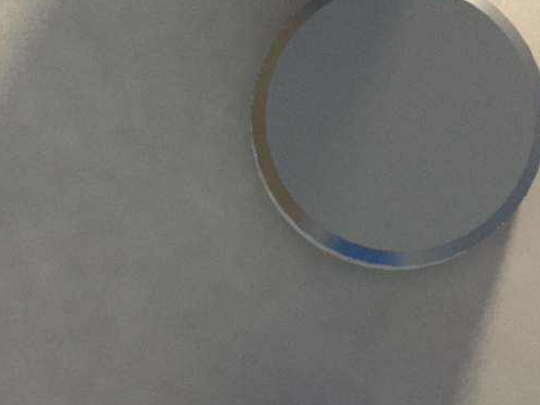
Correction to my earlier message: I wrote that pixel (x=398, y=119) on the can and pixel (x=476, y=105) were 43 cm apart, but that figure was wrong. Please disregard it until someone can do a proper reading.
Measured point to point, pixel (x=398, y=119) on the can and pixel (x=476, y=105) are 2.3 cm apart.
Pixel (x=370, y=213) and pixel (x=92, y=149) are 9.1 cm apart.
